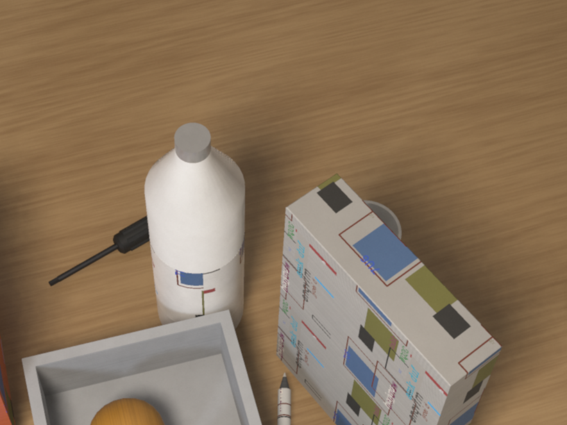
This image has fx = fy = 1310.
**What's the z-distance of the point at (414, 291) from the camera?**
103.6 cm

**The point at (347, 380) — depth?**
118.5 cm

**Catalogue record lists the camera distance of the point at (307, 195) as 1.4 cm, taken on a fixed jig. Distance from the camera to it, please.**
I think there's been a mix-up: it looks like 107.9 cm, not 1.4 cm.

